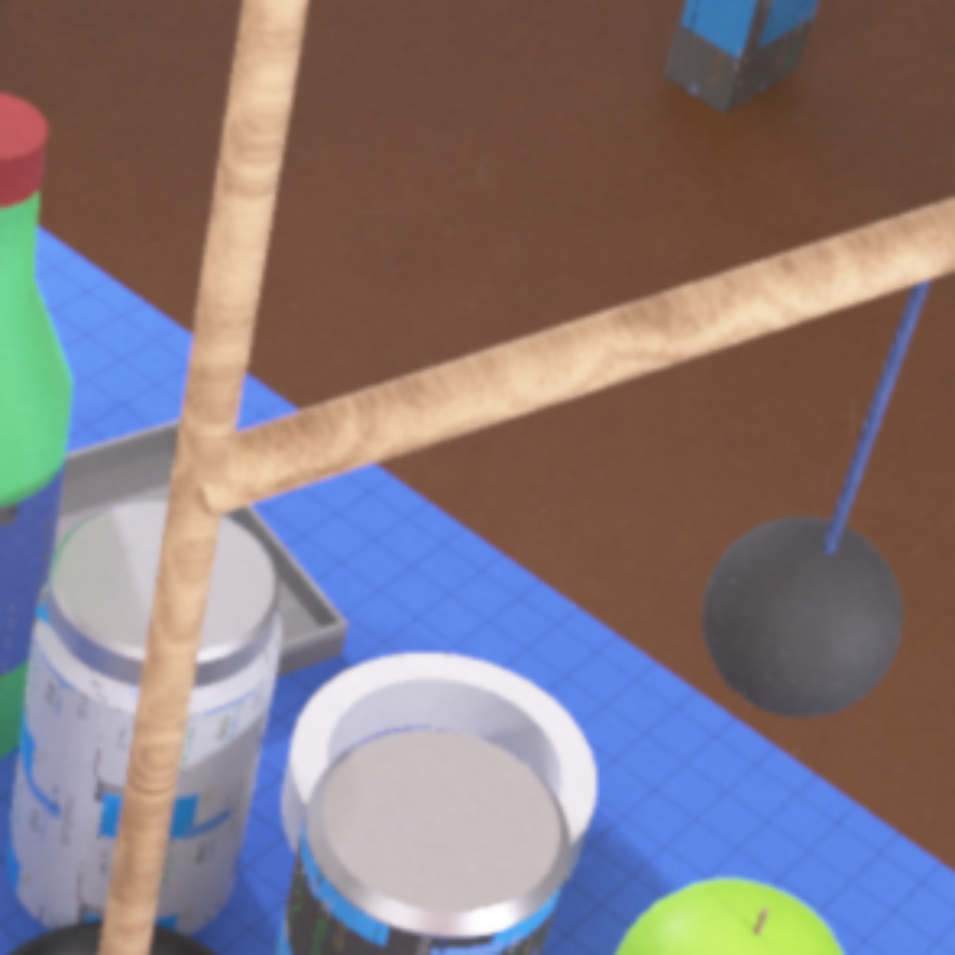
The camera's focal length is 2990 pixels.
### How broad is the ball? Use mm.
For the ball, the width is 43mm.

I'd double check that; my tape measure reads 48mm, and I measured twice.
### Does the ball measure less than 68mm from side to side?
yes

